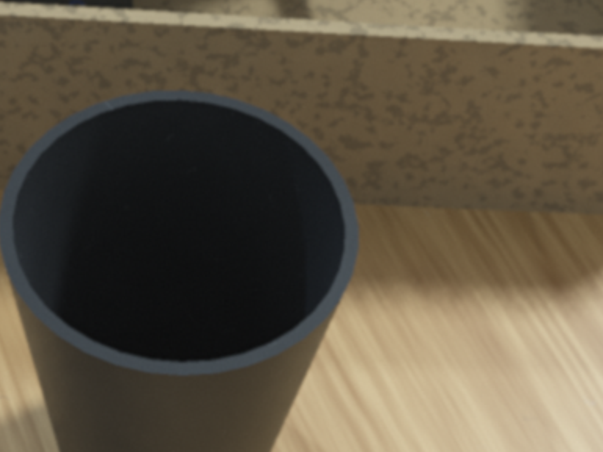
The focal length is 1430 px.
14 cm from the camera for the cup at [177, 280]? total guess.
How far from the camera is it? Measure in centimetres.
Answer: 38.1
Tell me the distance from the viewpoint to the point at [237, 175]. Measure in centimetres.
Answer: 35
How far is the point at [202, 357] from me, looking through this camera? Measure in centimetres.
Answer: 40.1
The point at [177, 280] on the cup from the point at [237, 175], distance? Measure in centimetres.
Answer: 4.4
